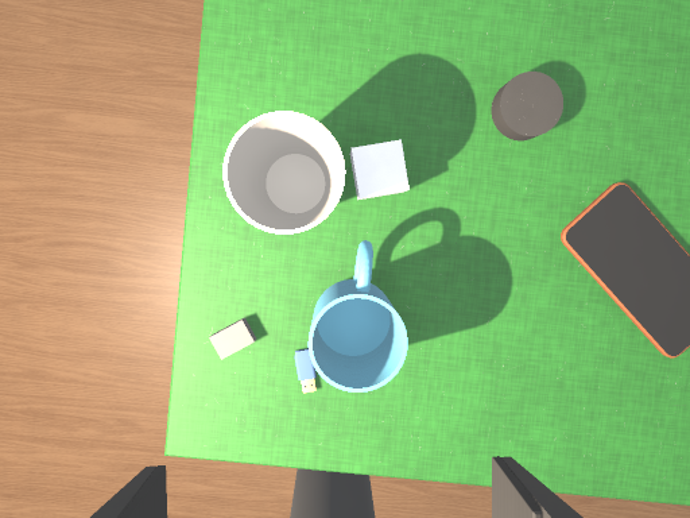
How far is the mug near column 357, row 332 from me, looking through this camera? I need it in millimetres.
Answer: 489 mm.
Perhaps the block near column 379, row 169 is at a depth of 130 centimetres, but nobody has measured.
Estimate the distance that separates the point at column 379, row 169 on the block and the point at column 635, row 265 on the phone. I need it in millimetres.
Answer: 243 mm.
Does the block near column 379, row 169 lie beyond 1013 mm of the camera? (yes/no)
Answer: No.
